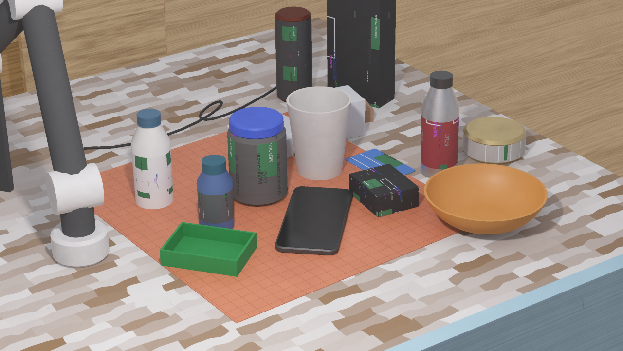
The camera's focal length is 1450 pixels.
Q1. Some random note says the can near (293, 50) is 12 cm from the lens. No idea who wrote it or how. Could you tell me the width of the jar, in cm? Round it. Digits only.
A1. 7

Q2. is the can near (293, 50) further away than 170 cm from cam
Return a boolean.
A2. true

